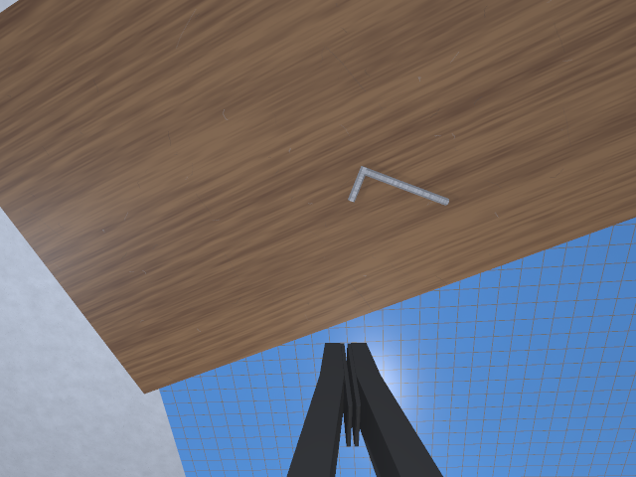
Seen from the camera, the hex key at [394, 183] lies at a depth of 0.205m.
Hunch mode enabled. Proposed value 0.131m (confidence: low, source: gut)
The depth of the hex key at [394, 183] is 0.205m.
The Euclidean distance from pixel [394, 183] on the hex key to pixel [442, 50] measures 0.084m.
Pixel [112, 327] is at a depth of 0.256m.
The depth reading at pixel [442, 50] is 0.183m.
